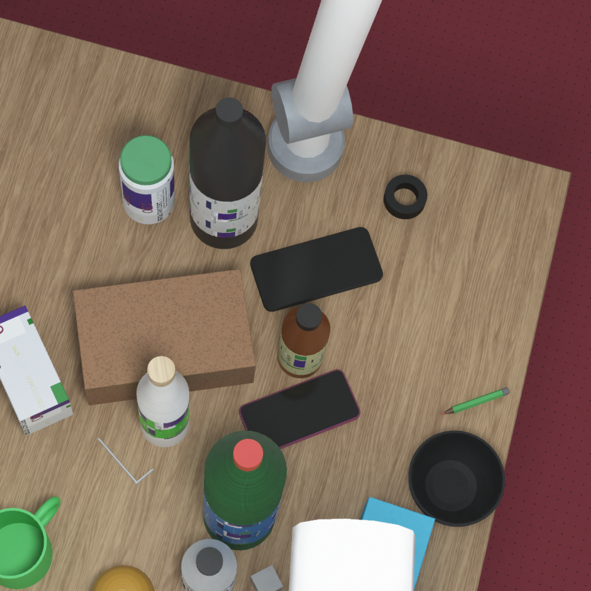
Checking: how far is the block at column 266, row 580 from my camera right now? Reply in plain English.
Somewhere near 1.79m.

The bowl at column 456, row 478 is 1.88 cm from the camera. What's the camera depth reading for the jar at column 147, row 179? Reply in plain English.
Around 1.84m.

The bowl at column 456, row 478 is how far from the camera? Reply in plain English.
I think there's been a mix-up: it looks like 1.88m, not 1.88 cm.

